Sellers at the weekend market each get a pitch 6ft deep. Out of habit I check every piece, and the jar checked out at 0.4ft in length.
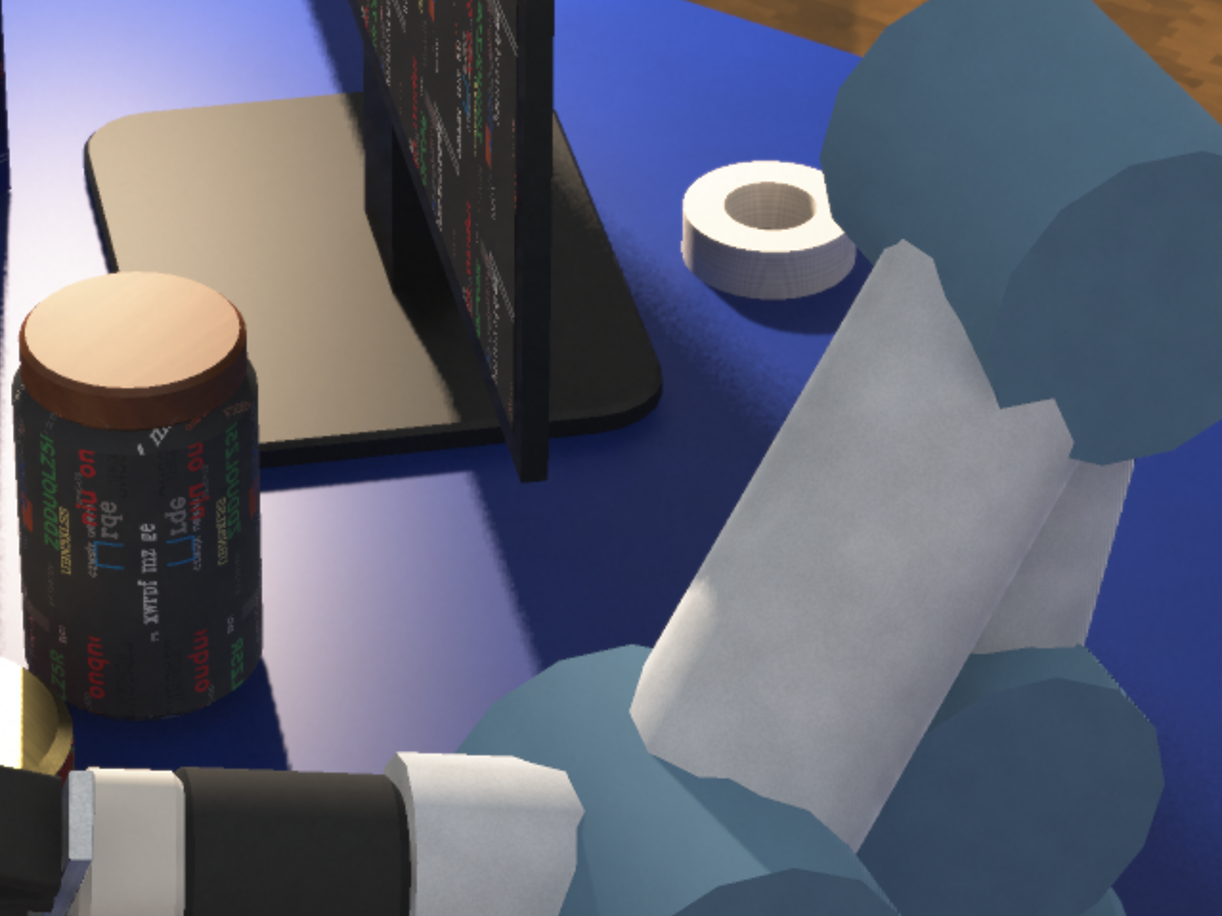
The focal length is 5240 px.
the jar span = 0.4ft
